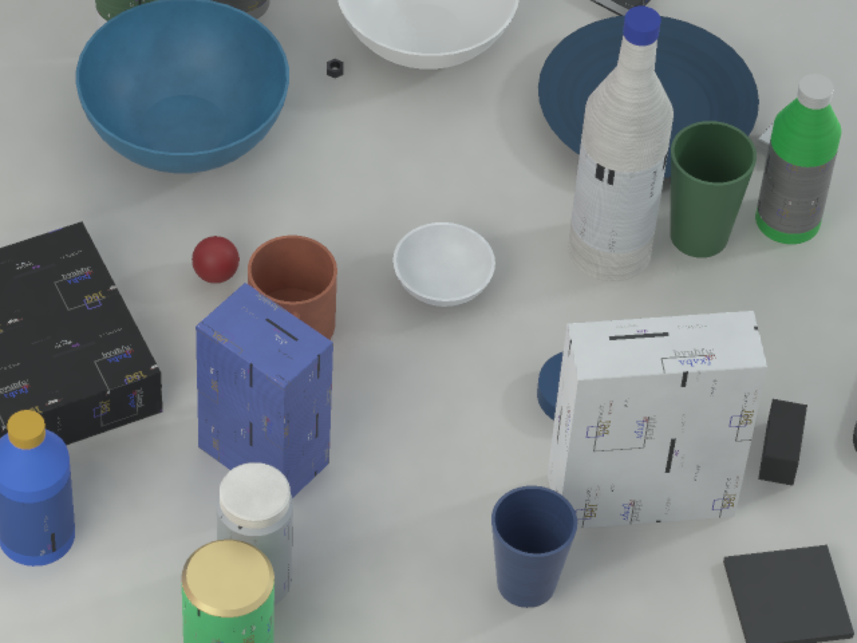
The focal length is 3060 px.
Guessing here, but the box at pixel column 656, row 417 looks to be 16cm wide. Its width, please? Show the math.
Depth ~ 251.0 cm
Edge pixels: (554, 427), (757, 412)
Apparent span = sqrt((757 - 554)**2 + (427 - 412)**2) = 204 px
Physical span = depth * apparent span / focal length = 251.0 * 204 / 3060 = 16.7 cm
